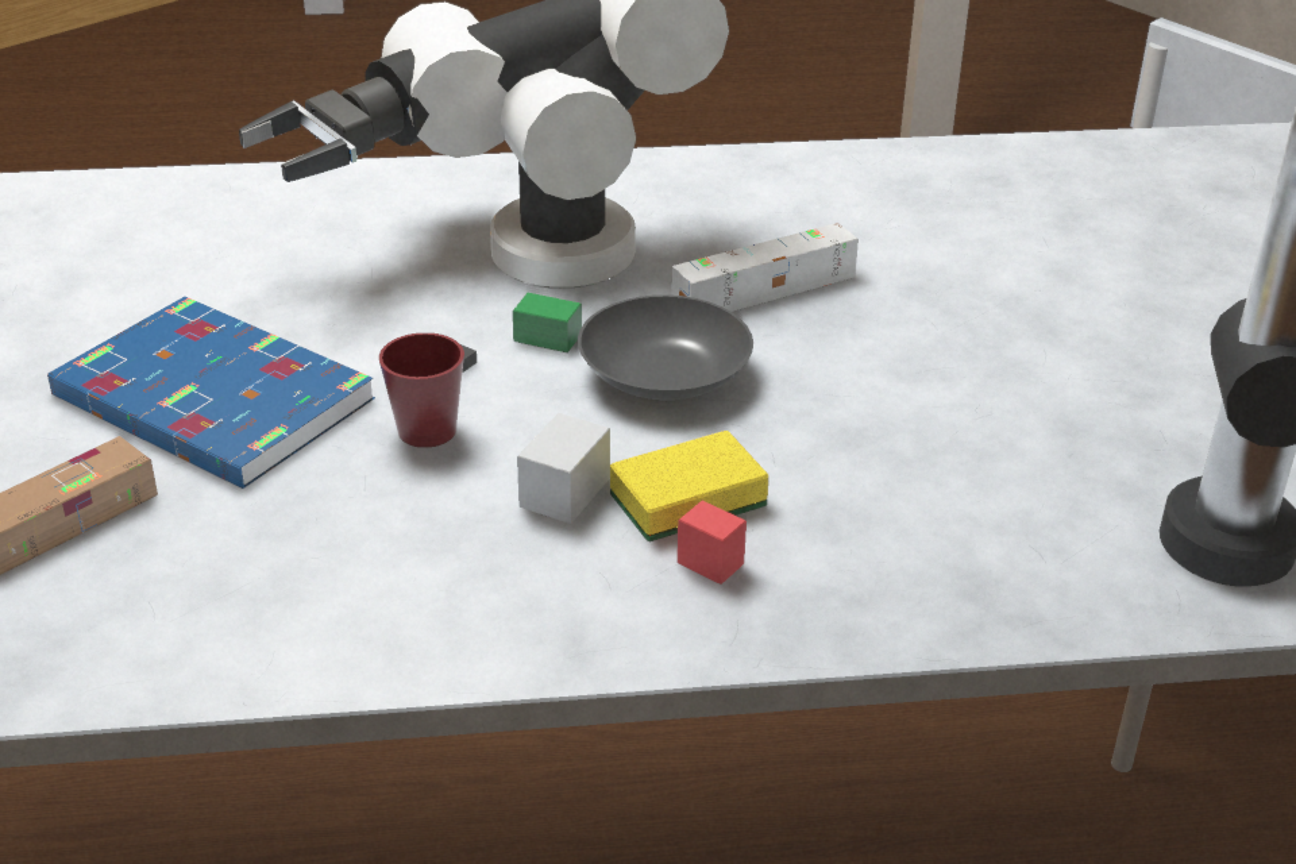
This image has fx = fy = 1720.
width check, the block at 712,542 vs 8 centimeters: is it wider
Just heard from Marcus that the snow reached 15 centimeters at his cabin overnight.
no
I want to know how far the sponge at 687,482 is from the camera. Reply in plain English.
The sponge at 687,482 has a depth from the camera of 136 centimeters.
